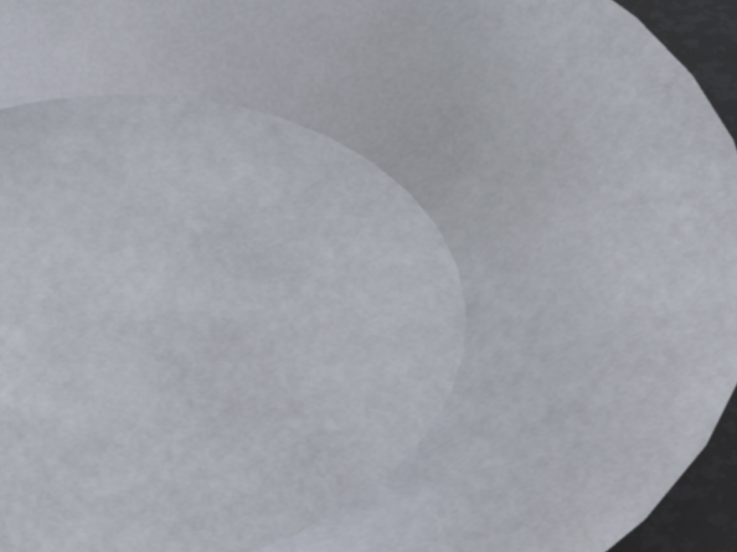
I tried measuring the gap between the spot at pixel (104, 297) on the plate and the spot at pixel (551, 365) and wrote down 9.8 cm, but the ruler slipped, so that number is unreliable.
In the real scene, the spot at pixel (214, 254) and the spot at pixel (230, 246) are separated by 0.3 cm, point to point.
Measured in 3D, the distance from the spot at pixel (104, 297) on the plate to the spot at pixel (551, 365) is 6 cm.
